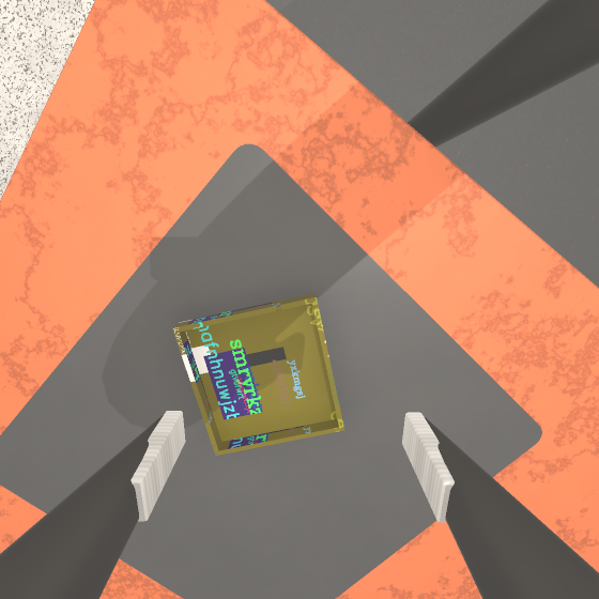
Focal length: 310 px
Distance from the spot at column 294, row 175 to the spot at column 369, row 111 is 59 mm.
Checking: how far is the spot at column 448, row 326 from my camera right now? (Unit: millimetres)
227 mm.

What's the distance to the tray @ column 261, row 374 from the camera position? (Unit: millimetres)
232 mm.

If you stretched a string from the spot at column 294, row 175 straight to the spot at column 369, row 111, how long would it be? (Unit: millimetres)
59 mm.

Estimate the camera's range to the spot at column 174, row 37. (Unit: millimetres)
182 mm.

